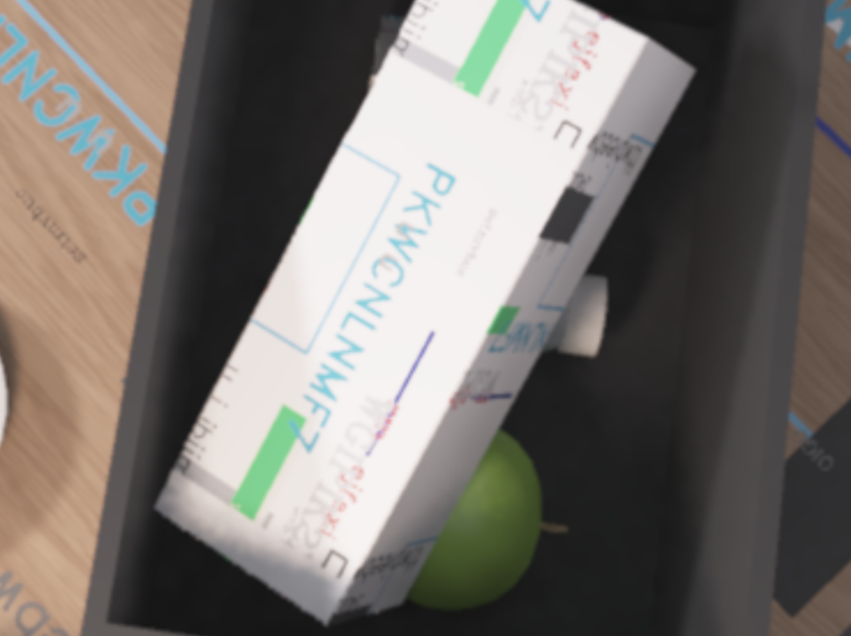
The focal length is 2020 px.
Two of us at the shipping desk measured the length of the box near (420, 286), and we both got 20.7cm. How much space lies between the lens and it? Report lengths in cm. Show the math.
True span = 20.7 cm (from the question)
Opposite edges: (266, 582), (573, 1)
Span in pixels = sqrt((573 - 266)**2 + (582 - 1)**2) = 657 px
Distance = focal length * true span / span in pixels = 2020 * 20.7 / 657 = 63.6 cm
